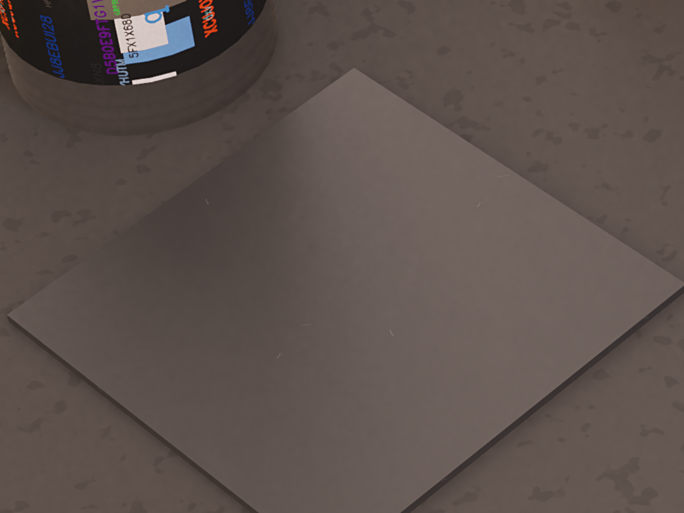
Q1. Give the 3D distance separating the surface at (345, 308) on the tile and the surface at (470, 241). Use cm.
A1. ~3 centimetres

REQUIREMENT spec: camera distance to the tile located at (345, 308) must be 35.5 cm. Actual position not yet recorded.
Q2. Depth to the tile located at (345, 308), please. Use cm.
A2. ~63.6 centimetres

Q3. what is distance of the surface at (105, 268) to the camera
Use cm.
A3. ~65.1 centimetres

